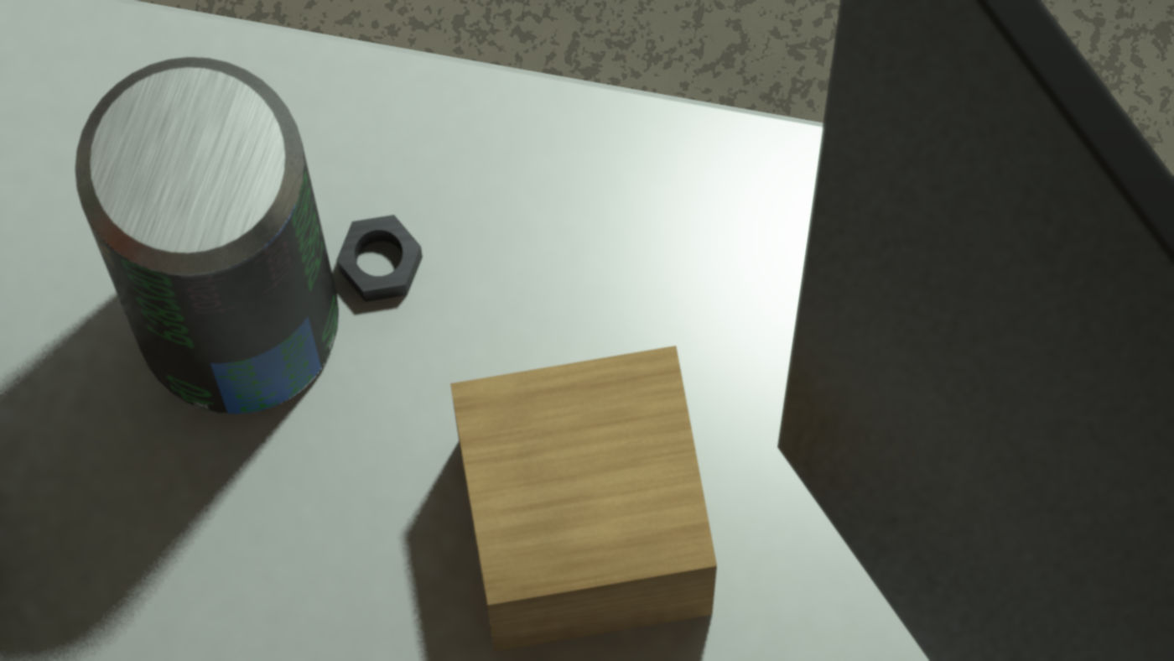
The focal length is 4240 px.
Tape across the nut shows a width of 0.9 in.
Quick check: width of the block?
2.3 in

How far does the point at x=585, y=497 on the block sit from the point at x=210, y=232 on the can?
5.1 in

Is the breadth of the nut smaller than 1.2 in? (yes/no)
Yes

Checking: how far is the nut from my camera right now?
45.8 in

